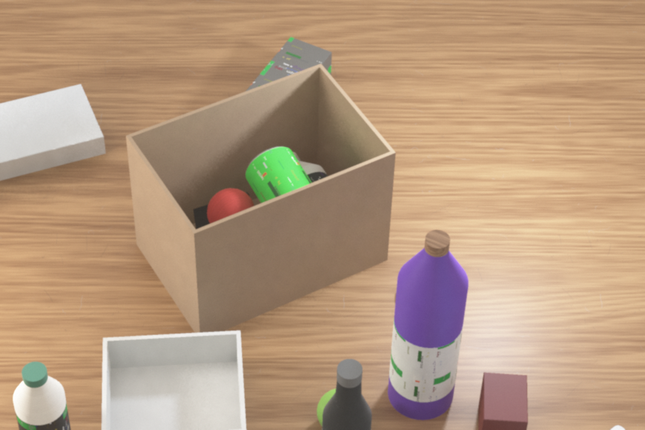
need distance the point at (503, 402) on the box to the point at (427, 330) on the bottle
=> 0.5 ft
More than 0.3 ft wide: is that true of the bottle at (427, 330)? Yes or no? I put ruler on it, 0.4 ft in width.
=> yes
